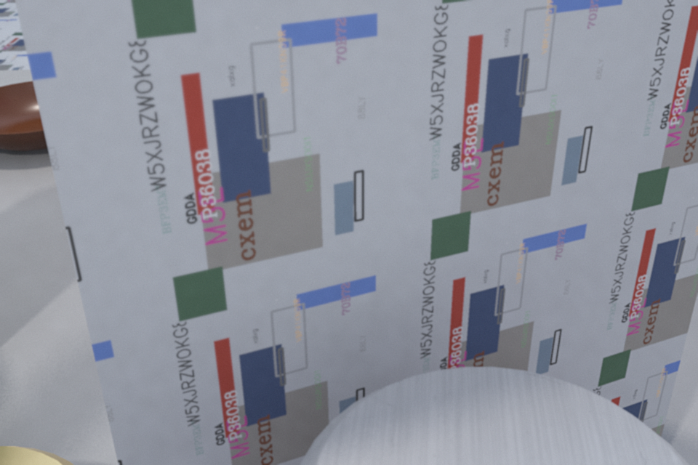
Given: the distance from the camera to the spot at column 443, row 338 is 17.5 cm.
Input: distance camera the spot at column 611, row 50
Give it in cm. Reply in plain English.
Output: The spot at column 611, row 50 is at a depth of 15.7 cm.
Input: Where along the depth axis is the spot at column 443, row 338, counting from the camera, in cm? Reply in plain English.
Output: The distance between the lens and the spot at column 443, row 338 is 17.5 cm.
